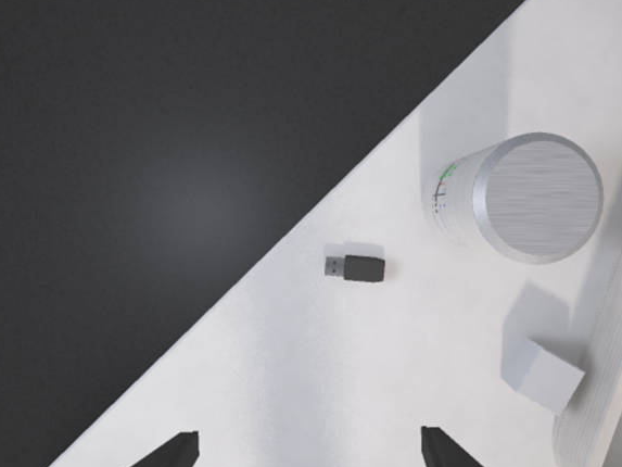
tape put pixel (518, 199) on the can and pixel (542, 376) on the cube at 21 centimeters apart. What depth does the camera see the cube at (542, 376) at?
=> around 44.3 centimeters
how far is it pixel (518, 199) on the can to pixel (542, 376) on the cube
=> 21 centimeters
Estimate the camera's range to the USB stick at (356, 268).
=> around 47.5 centimeters
